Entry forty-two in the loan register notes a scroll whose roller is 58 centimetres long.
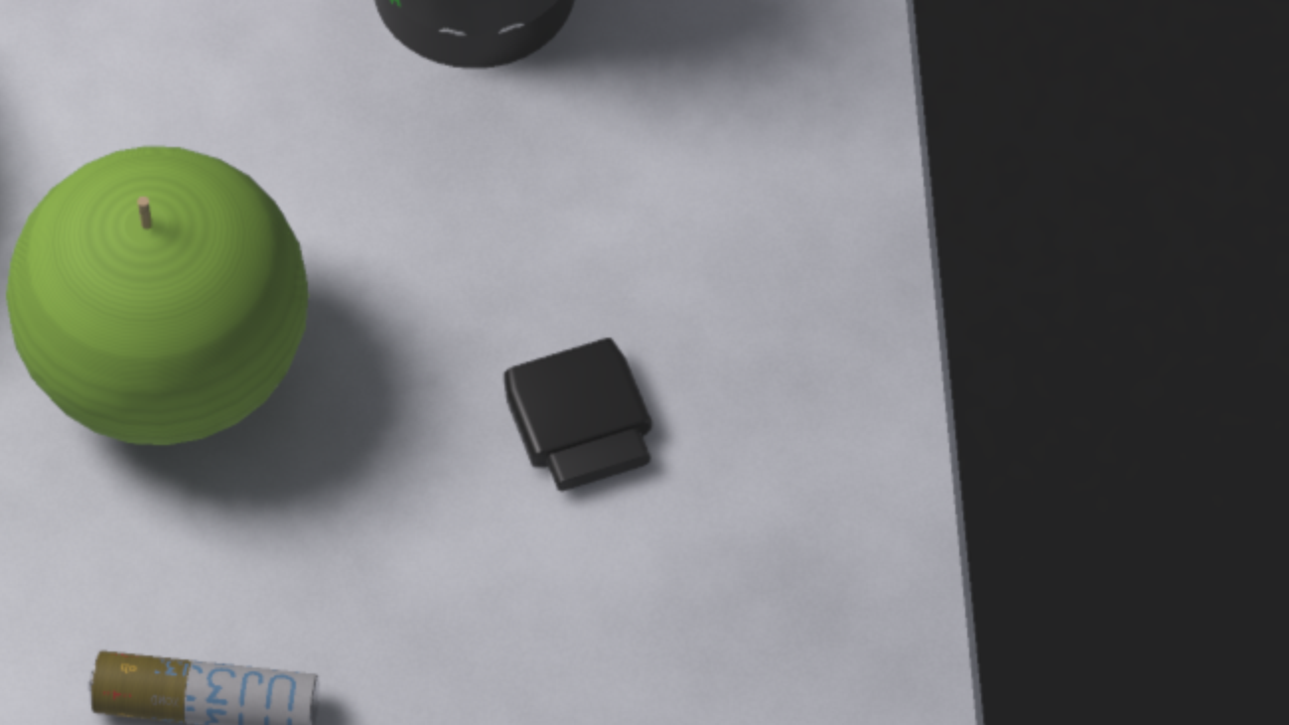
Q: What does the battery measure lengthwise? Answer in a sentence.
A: Along its longest axis, the battery measures 5.1 centimetres.
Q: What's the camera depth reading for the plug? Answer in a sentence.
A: The range from the camera to the plug is 93.7 centimetres.
